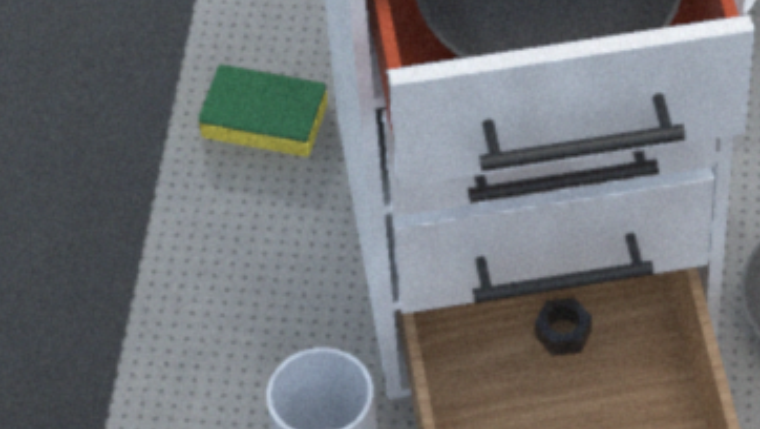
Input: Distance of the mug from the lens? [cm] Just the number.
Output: 203
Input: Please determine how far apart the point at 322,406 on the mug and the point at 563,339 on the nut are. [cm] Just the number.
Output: 19
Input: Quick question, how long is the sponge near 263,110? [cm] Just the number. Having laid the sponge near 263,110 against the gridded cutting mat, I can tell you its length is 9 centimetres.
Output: 9
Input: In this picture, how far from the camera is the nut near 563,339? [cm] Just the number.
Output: 194
